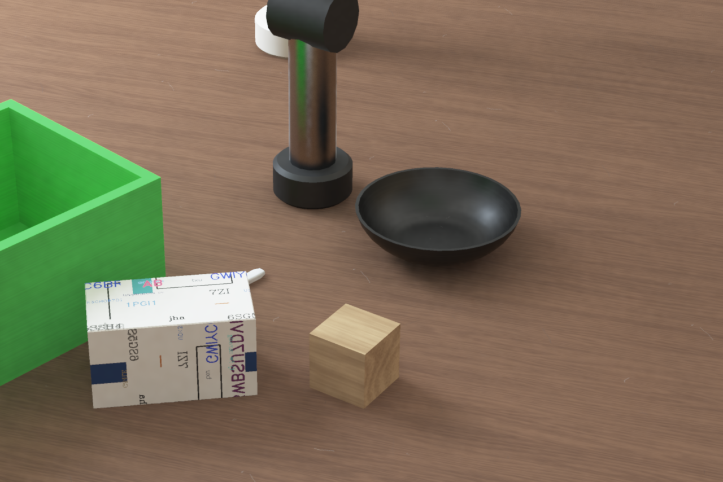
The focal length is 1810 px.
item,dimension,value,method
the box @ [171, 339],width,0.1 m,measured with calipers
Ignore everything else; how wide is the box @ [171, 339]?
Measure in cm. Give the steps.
Real span = 10.0 cm (as stated)
There's nothing to calculate: the width is 10.0 cm.
